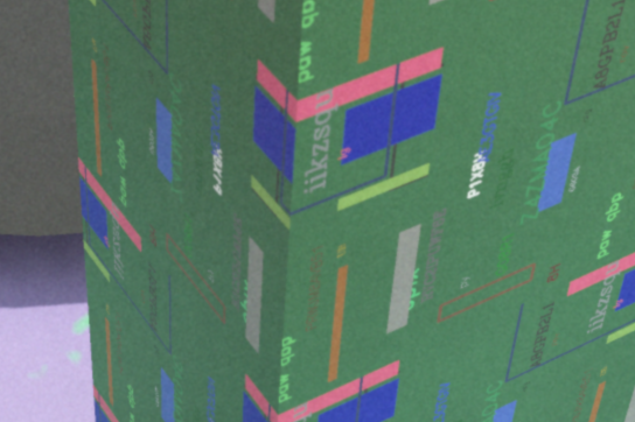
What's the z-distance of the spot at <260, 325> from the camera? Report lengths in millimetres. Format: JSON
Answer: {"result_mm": 228}
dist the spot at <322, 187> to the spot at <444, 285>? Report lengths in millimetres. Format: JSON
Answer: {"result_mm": 38}
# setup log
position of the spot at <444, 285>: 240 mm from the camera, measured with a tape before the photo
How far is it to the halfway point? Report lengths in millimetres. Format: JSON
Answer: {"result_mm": 120}
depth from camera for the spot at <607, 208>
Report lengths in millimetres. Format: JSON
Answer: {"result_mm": 252}
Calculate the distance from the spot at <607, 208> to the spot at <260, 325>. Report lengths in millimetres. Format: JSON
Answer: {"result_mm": 59}
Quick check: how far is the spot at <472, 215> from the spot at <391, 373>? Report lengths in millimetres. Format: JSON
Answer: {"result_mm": 30}
